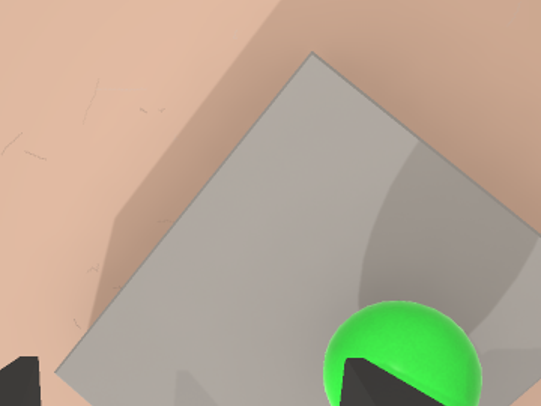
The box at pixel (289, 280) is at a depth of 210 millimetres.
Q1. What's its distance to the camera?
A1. 210 millimetres.

